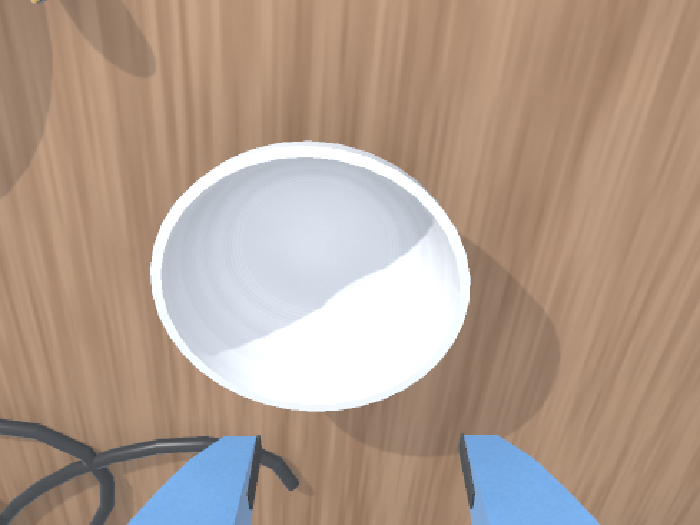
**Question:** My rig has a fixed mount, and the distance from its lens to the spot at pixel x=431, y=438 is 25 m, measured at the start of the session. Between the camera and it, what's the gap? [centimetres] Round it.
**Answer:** About 25 centimeters, going by the photo. Is 25 m a typo?

